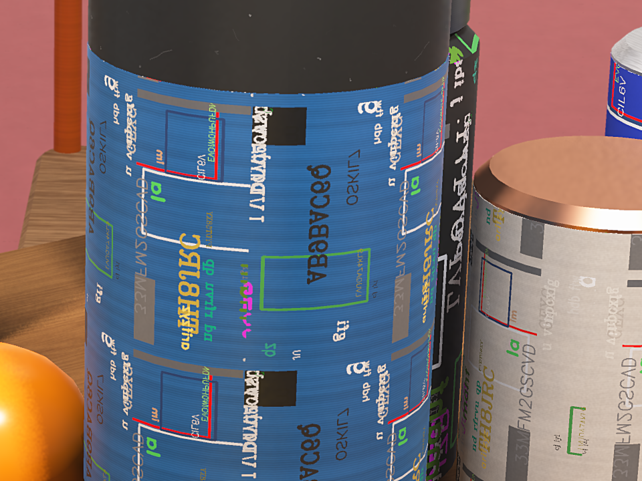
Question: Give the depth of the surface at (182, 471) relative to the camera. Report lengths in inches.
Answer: 25.4 inches

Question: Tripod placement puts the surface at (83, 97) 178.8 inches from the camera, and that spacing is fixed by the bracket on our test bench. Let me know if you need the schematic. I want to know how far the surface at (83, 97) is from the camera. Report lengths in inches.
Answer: 178.8 inches

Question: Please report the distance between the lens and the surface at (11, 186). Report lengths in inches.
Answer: 160.3 inches

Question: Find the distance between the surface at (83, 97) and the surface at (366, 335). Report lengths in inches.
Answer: 154.8 inches

